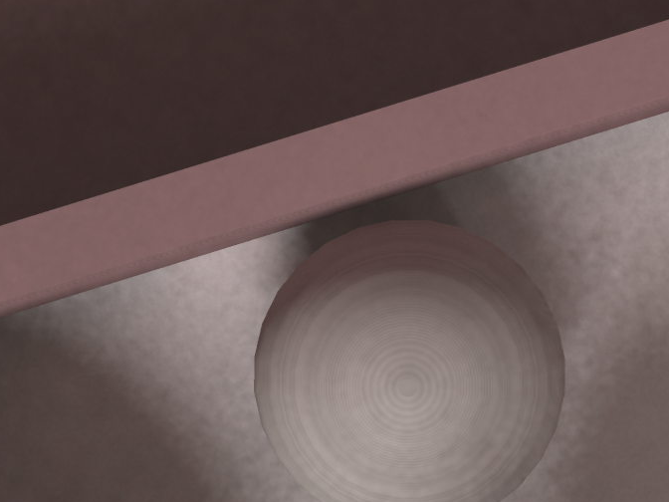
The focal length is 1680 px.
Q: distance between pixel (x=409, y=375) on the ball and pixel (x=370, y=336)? 0.9cm
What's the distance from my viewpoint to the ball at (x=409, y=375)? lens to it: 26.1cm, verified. 26.1cm
